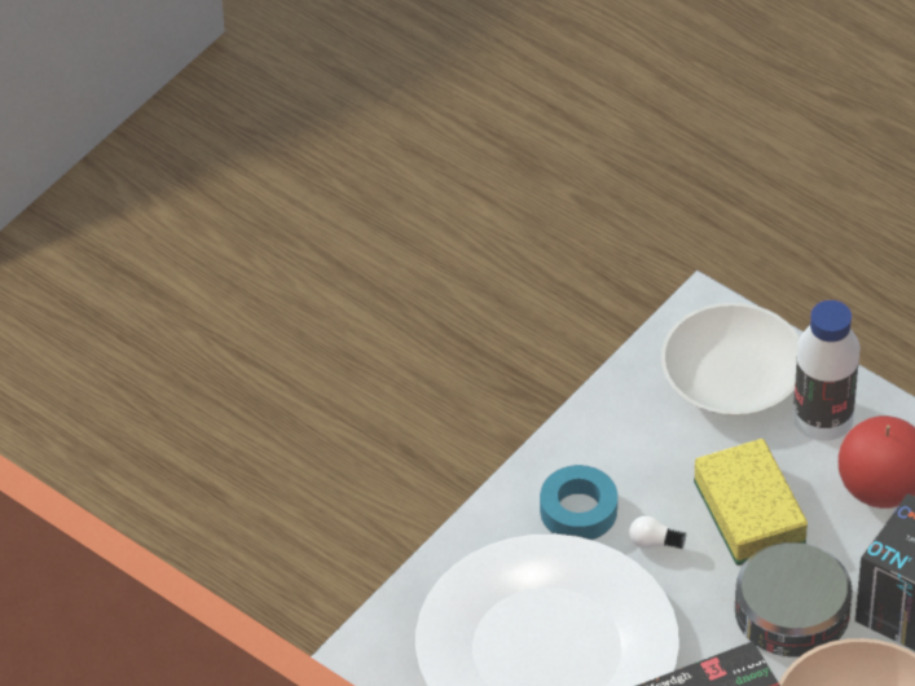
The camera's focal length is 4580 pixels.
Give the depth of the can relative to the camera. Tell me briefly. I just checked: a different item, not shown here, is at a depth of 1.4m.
3.32m or so.
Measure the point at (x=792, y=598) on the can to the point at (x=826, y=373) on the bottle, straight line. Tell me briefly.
Around 0.18m.
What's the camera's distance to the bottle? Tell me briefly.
It's about 3.4m away.
